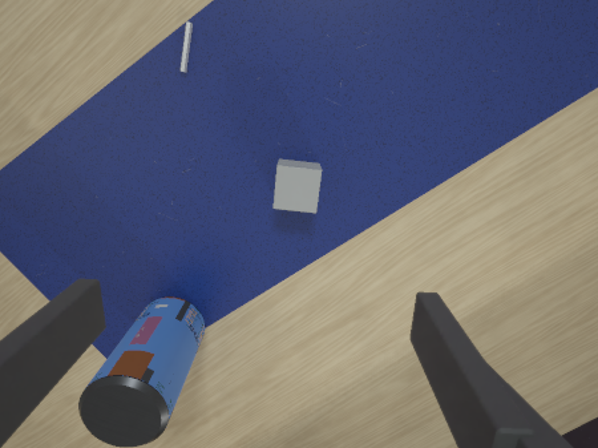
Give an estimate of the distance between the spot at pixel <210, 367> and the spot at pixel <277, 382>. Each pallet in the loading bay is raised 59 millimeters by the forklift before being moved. 75 millimeters.
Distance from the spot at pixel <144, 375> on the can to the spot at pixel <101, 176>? 182 millimeters.
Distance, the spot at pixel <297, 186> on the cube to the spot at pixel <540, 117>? 223 millimeters.
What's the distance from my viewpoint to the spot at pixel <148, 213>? 352 millimeters.
